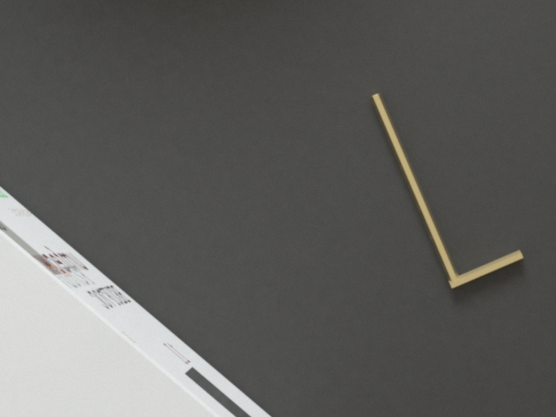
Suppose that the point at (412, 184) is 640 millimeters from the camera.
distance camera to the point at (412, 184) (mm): 640
